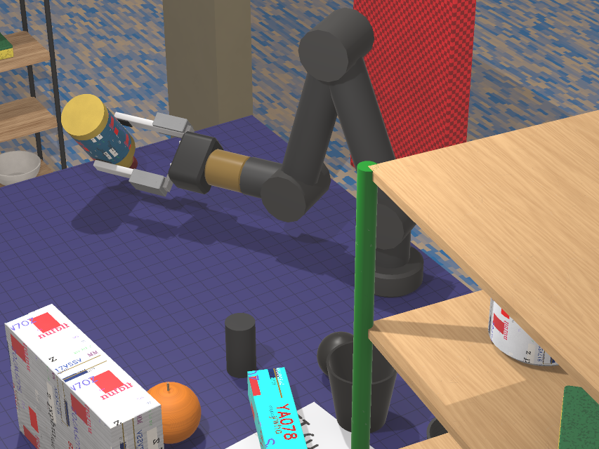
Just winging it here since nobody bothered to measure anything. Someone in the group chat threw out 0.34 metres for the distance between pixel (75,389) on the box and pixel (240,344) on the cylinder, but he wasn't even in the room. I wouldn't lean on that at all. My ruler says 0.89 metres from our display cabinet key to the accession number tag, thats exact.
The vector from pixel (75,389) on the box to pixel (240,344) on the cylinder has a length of 0.28 metres.
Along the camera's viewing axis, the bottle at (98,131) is 1.89 metres out.
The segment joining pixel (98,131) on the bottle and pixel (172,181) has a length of 0.12 metres.
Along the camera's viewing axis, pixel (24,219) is 1.97 metres out.
